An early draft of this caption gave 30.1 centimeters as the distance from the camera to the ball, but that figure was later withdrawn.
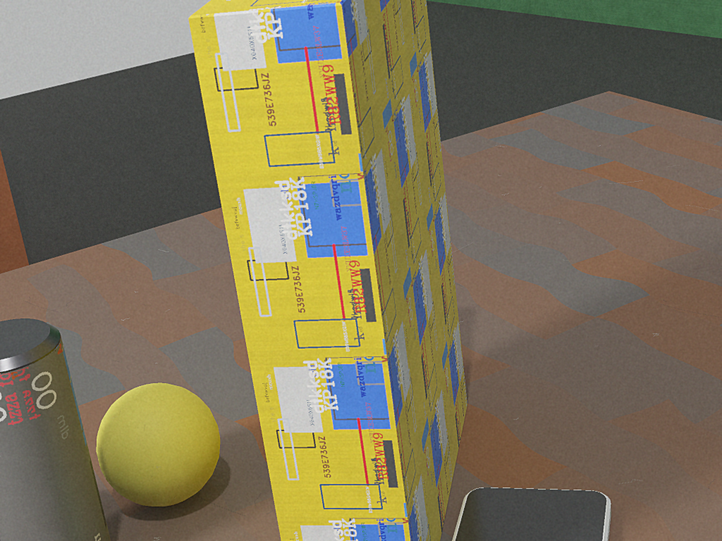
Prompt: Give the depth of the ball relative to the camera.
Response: Maybe 65.3 centimeters.

